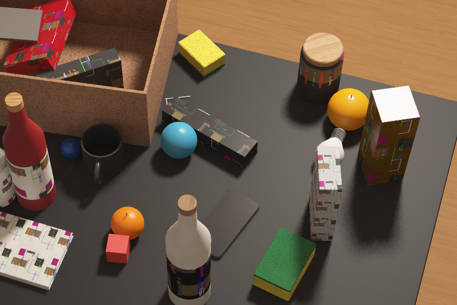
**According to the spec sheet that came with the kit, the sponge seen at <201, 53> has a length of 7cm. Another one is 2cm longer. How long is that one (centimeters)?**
9

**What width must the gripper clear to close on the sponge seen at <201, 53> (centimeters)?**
5

